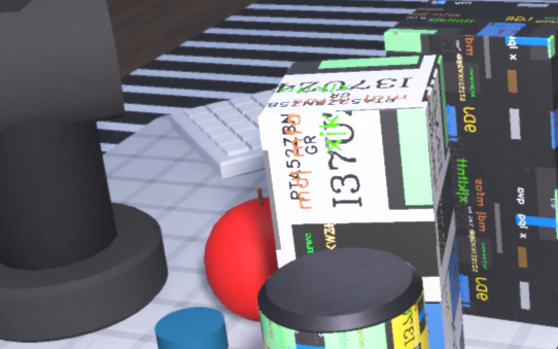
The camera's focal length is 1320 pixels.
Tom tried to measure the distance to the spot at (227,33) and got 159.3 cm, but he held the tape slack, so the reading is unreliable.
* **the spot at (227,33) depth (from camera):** 130.9 cm
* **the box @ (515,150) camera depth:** 67.5 cm
